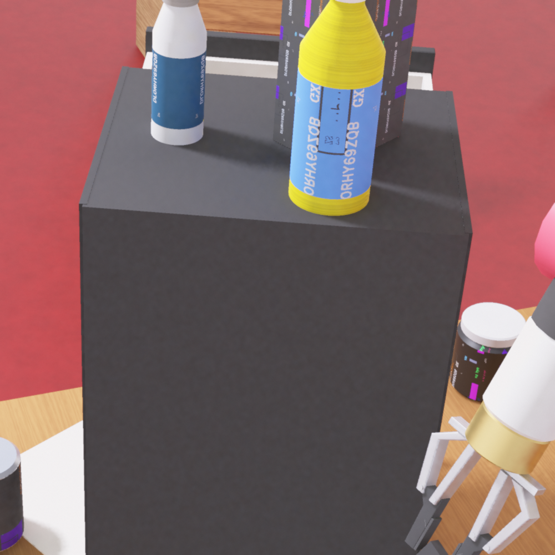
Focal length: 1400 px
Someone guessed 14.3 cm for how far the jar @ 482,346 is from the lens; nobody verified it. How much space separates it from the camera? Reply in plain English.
Measured from the camera, the jar @ 482,346 is 174.3 cm away.
